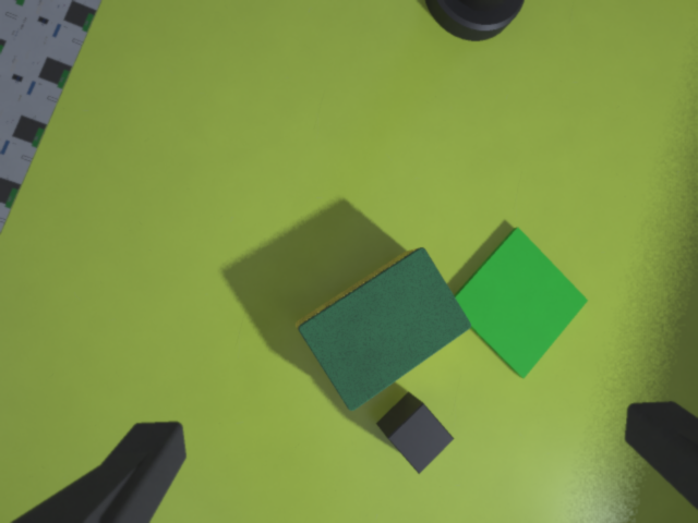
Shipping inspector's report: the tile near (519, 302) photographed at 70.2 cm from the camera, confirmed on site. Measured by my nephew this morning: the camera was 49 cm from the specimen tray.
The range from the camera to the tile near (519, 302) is 70.2 cm.
